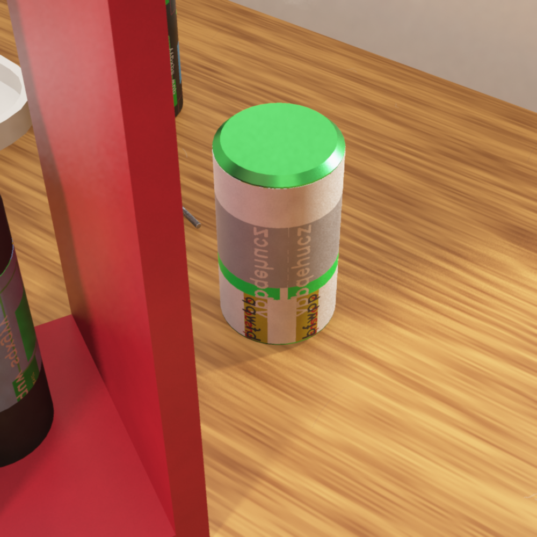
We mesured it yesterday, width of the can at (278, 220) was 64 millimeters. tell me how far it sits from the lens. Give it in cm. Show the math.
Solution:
Physical size ≈ 6.4 cm (from the question)
Endpoints: (216, 224), (340, 224)
Size in the image = 340 − 216 = 124 px
Focal length ≈ 1020 px
Distance = focal length × physical size ÷ size in the image = 1020 × 6.4 ÷ 124 = 52.6 cm
